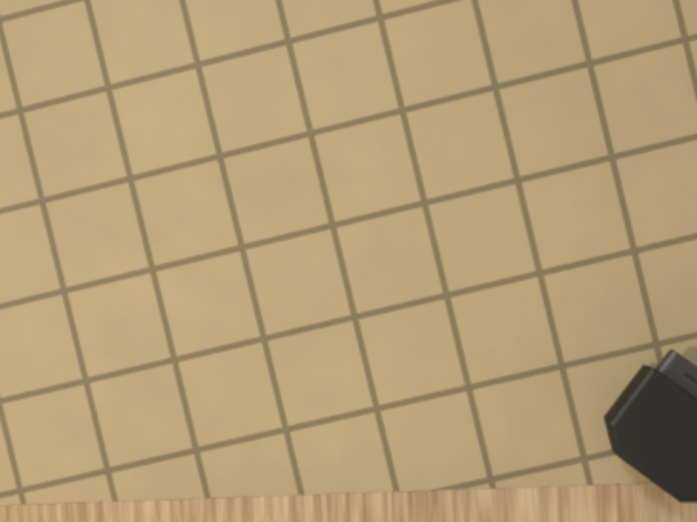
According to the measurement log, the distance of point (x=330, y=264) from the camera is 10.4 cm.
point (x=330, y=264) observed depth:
10.4 cm
